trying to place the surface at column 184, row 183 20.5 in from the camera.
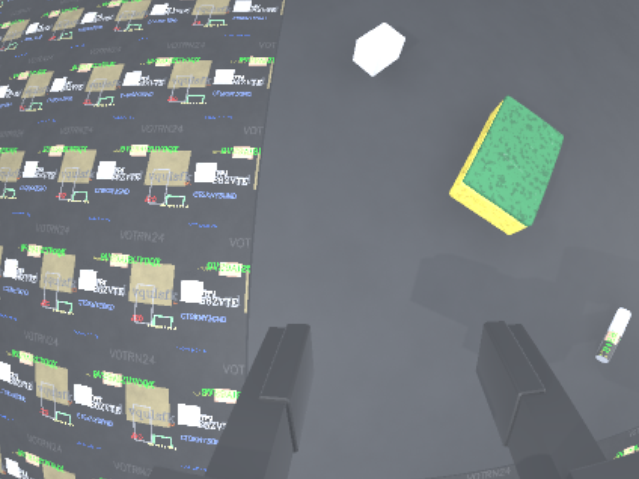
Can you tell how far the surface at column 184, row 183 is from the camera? 40.3 in
